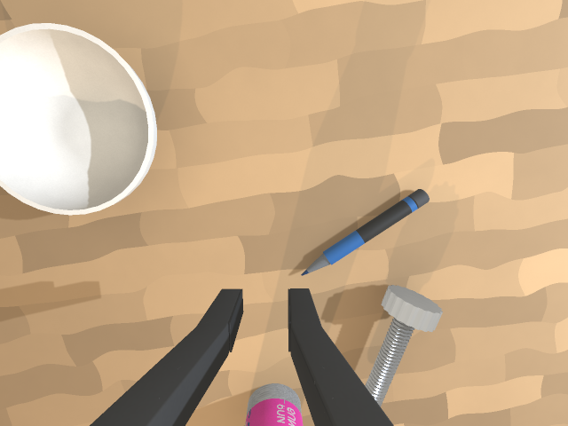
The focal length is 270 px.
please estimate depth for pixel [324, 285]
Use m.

0.213 metres

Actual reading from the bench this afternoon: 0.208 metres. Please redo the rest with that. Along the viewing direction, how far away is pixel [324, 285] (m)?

0.208 metres

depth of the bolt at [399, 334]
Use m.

0.19 metres

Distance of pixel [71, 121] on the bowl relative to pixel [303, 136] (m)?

0.156 metres

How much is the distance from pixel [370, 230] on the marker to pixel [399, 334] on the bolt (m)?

0.076 metres

